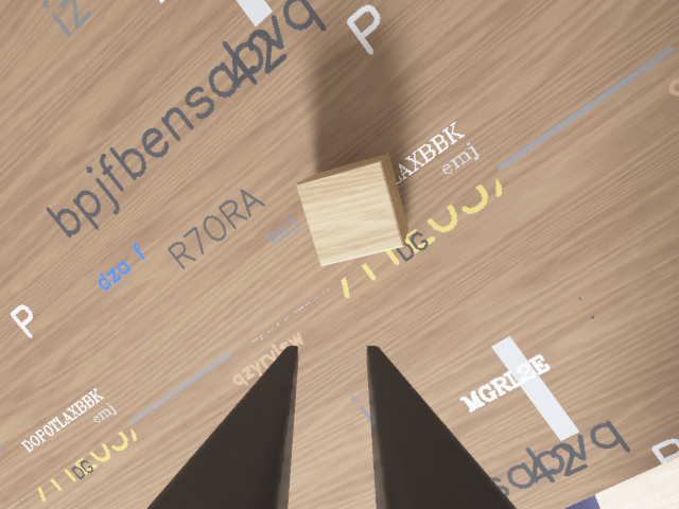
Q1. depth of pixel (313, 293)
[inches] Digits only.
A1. 14.8

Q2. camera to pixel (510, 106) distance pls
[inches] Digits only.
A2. 12.6

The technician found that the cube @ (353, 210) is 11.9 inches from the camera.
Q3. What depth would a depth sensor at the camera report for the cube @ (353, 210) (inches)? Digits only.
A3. 11.9

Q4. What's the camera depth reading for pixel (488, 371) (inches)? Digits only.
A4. 14.5

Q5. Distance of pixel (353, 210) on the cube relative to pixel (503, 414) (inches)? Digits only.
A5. 7.5

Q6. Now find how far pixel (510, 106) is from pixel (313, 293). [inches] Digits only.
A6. 7

